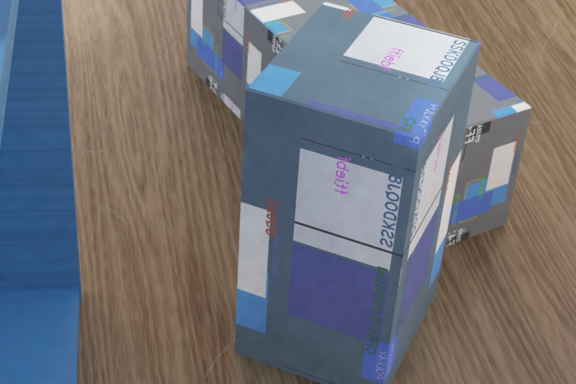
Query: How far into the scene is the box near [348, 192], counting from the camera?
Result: 41.7 centimeters
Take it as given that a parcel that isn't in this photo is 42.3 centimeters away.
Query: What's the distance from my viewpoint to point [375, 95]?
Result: 41.1 centimeters
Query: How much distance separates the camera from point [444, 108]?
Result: 41.6 centimeters
